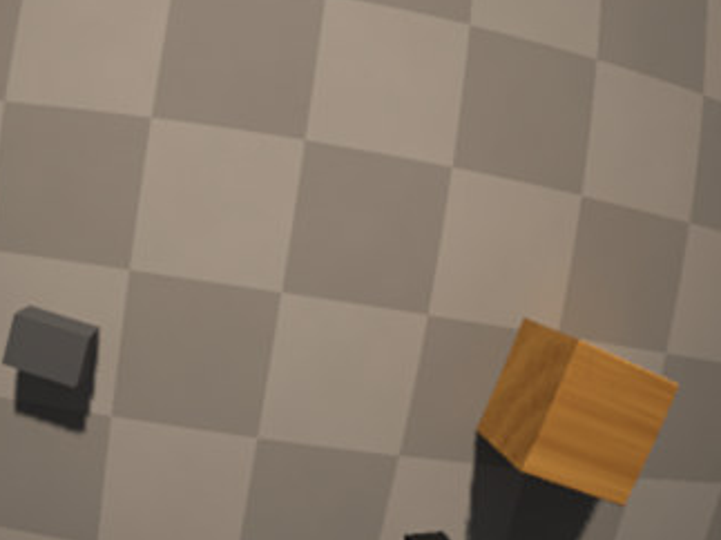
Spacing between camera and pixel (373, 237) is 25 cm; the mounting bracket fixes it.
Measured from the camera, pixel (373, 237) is 25 cm away.
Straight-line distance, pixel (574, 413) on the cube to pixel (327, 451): 9 cm.
